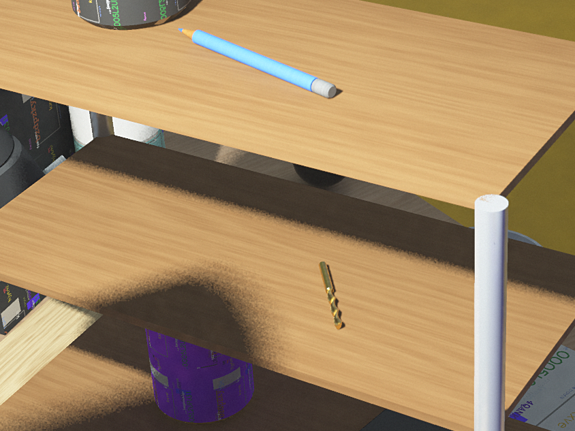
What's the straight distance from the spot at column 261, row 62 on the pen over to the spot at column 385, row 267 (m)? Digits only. 0.175
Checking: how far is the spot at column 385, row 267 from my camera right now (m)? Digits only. 1.031
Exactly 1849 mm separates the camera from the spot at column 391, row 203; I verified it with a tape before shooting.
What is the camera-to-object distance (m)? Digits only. 1.849
